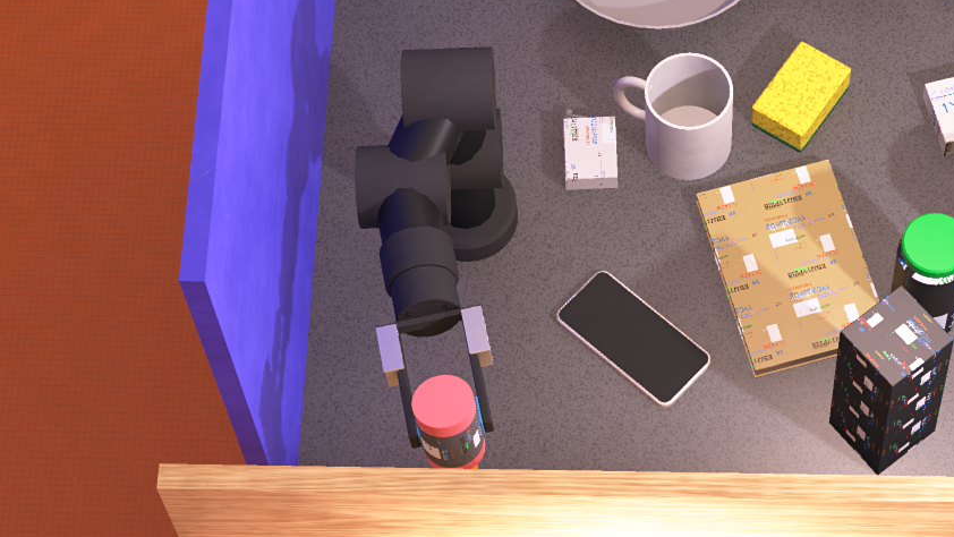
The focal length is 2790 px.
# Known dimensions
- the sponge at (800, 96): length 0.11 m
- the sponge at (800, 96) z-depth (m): 3.06
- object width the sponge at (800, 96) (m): 0.07
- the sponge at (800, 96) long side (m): 0.11
